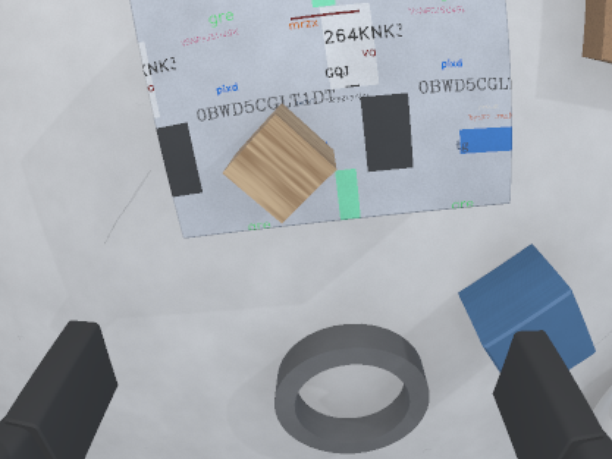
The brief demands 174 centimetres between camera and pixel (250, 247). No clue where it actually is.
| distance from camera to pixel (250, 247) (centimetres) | 25 |
